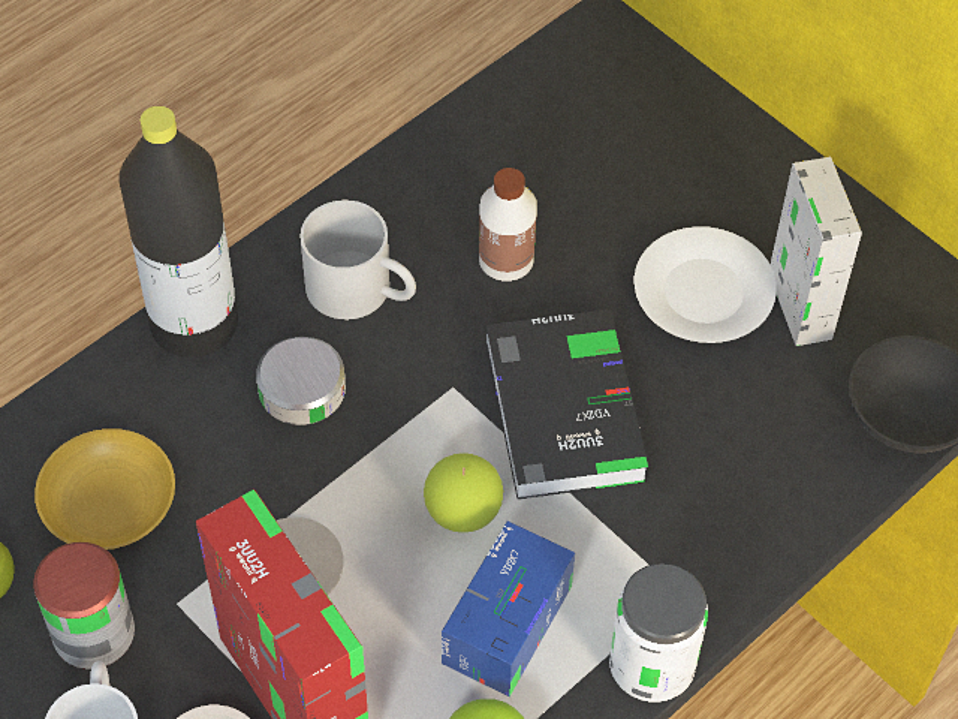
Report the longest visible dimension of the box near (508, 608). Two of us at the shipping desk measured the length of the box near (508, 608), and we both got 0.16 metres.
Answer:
No need to estimate: it's 0.16 metres.
